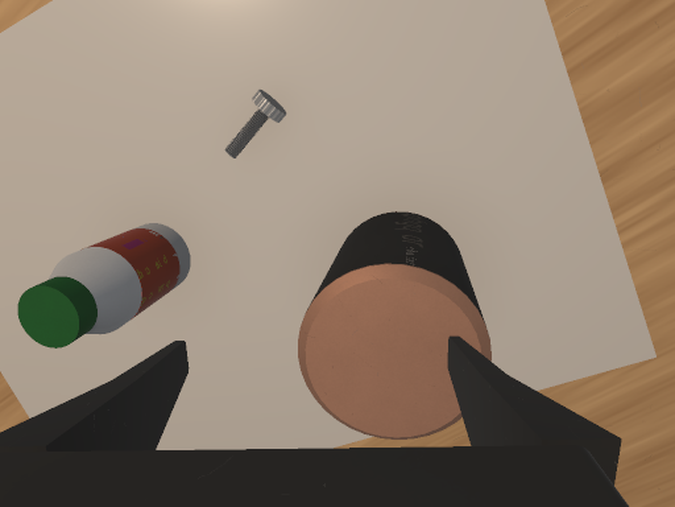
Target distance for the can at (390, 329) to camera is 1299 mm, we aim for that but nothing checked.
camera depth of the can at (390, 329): 177 mm.
